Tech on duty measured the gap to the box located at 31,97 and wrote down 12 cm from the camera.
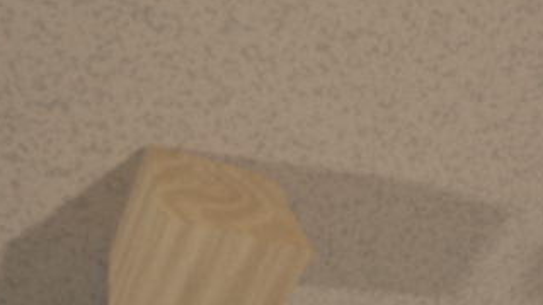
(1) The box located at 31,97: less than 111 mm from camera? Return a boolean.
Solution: false
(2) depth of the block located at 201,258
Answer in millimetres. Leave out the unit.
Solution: 109
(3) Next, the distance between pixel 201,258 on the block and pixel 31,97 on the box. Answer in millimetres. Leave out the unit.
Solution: 51
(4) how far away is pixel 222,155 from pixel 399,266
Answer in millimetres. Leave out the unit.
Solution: 67
